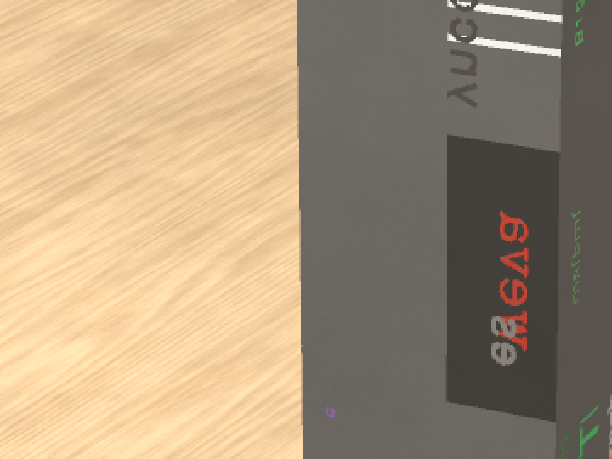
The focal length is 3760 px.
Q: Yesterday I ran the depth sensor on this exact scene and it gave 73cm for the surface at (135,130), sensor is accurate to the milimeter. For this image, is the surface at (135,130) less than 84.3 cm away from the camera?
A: Yes
